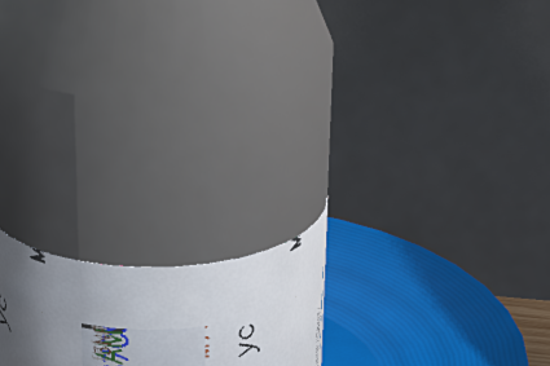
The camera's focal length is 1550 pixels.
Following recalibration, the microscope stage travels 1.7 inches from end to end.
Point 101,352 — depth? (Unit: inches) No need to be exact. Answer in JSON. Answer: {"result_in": 13}
